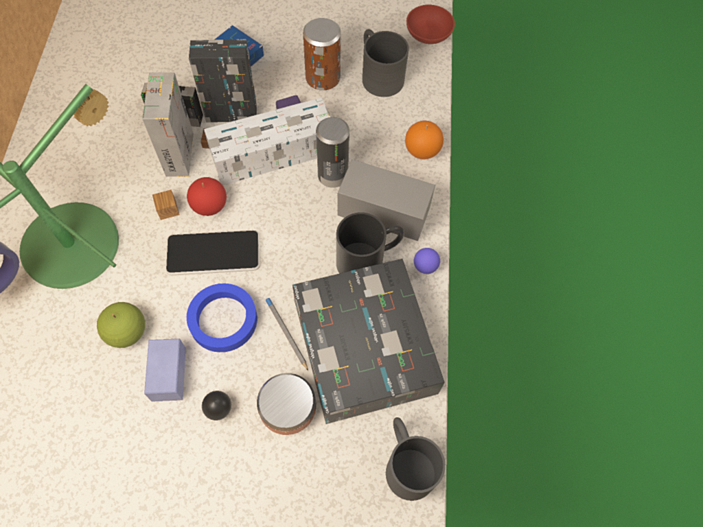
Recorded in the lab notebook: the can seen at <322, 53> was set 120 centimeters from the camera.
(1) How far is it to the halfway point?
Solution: 60 centimeters
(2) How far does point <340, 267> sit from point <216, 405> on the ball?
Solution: 29.5 centimeters
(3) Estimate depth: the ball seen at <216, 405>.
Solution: 97.8 centimeters
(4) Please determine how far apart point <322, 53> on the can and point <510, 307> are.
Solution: 113.6 centimeters
